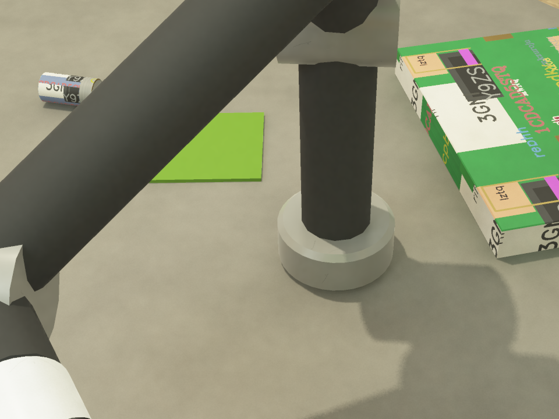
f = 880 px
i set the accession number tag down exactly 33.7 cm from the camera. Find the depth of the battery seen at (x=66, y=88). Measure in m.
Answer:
about 0.767 metres
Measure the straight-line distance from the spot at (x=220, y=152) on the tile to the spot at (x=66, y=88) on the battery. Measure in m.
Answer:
about 0.155 metres
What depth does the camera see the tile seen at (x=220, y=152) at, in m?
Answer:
about 0.723 metres
